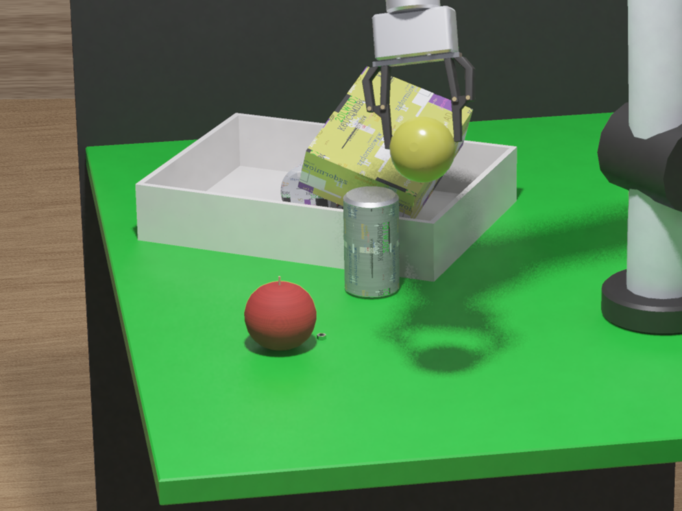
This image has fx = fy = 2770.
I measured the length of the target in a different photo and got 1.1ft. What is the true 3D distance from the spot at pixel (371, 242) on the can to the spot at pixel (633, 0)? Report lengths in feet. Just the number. 1.4
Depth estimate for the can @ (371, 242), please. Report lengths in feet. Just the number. 10.7
